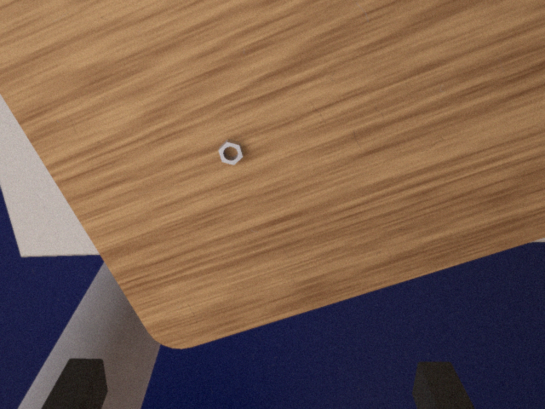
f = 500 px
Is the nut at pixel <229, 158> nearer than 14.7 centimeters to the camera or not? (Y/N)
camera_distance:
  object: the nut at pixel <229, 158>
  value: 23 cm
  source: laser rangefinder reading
N.
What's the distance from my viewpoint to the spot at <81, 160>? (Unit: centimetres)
23.5 centimeters.
